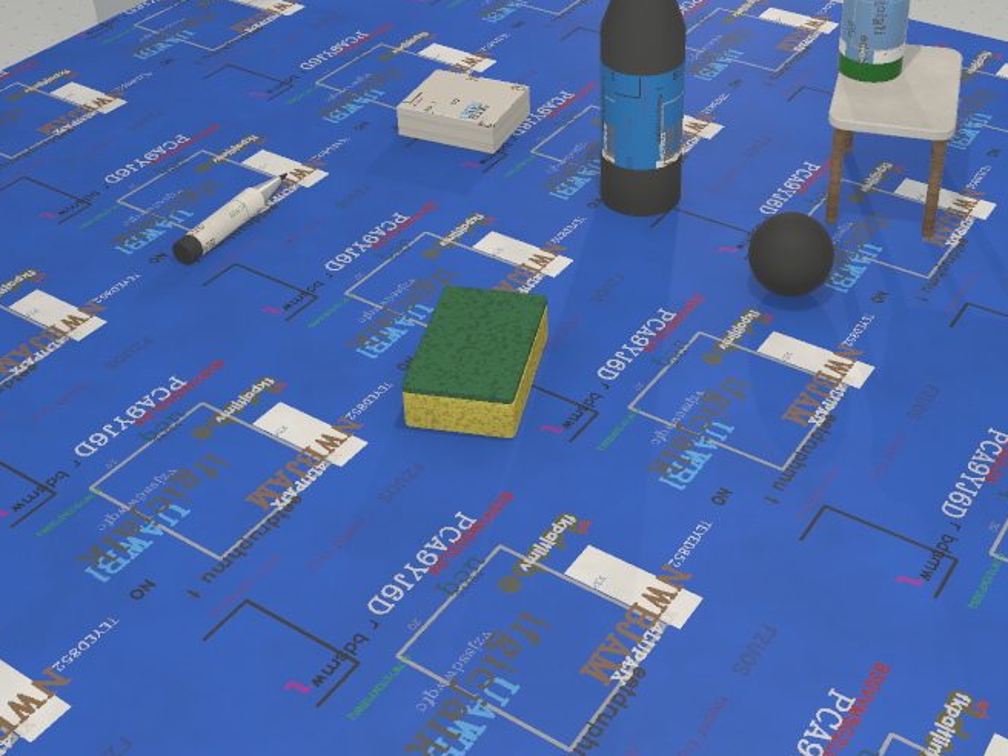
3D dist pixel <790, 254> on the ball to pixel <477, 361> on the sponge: 220 millimetres.
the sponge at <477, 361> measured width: 74 millimetres.
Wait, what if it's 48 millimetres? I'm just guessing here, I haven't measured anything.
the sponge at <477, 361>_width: 74 millimetres.
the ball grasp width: 54 millimetres.
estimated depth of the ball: 936 millimetres.
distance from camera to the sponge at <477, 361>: 867 millimetres.
